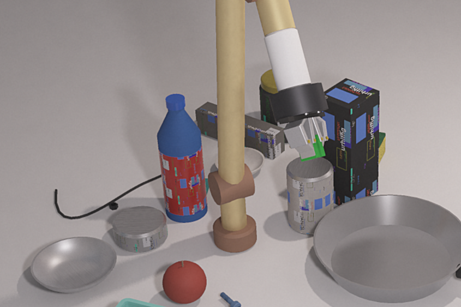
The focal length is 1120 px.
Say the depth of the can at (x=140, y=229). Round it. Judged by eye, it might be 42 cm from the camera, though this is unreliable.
about 176 cm
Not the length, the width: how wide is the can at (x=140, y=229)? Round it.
about 8 cm
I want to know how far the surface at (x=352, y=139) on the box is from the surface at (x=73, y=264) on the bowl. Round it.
about 48 cm
